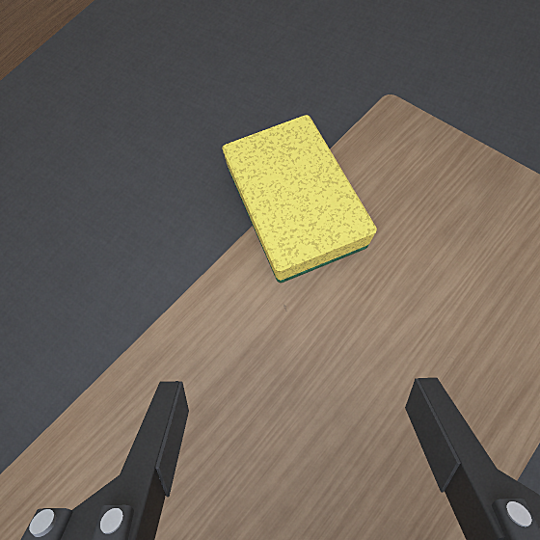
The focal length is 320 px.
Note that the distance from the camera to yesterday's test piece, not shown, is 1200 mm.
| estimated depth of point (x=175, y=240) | 254 mm |
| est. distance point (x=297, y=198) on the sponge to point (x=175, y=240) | 104 mm |
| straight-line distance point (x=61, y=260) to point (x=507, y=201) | 356 mm |
